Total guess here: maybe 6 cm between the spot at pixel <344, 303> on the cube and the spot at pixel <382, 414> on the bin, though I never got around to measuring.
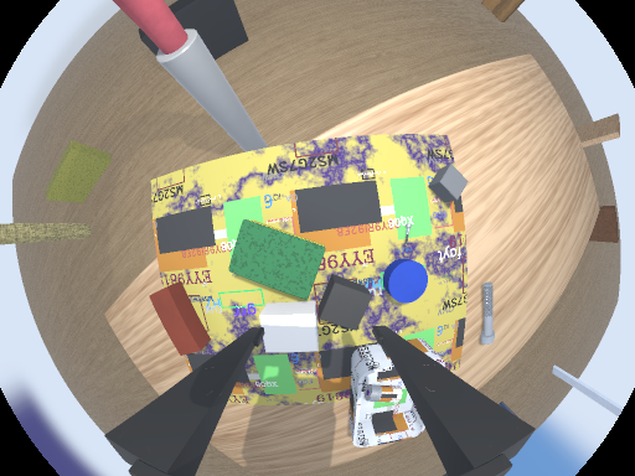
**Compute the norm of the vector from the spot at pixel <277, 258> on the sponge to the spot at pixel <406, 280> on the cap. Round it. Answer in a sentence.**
I get 15 cm.

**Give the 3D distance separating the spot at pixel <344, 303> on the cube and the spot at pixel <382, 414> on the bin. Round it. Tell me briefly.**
Estimated: 24 cm.

